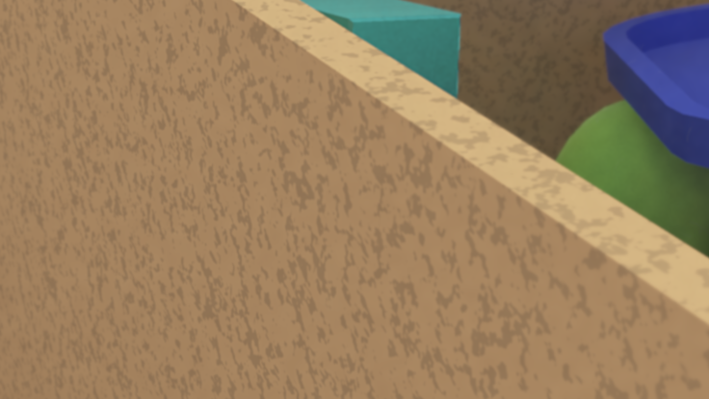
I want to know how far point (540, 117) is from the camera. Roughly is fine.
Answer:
approximately 23 in
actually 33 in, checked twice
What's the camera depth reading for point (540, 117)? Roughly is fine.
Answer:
33 in
